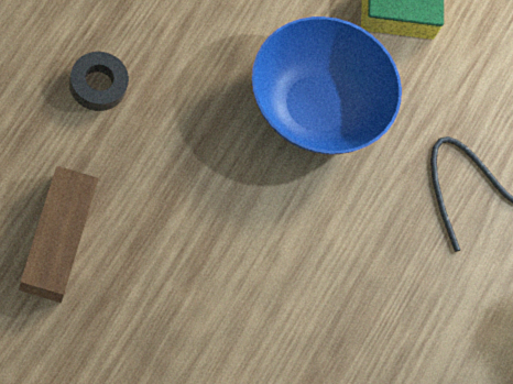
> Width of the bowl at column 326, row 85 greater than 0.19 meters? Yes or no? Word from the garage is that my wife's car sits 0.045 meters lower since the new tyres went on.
No
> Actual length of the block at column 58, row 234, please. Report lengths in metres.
Approximately 0.14 meters
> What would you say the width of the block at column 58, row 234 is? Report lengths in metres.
Approximately 0.05 meters
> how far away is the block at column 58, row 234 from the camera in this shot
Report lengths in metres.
Approximately 1.79 meters
